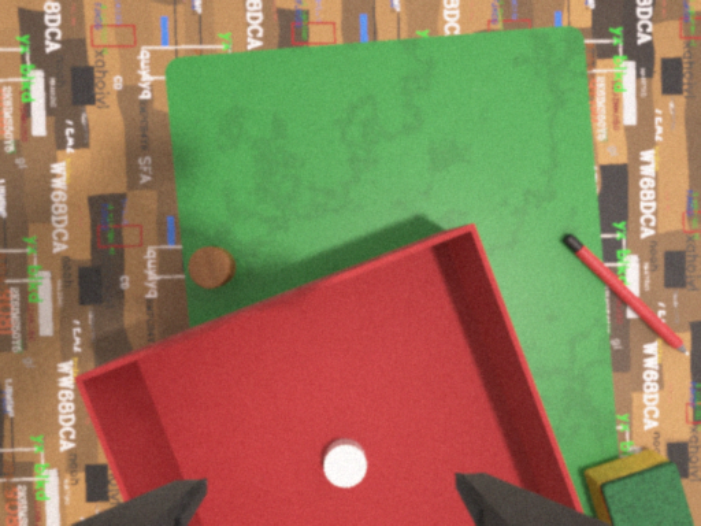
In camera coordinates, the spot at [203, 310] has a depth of 364 millimetres.
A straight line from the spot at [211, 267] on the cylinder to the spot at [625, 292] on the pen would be 319 millimetres long.
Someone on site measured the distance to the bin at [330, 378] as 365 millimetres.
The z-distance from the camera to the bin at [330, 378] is 365 millimetres.
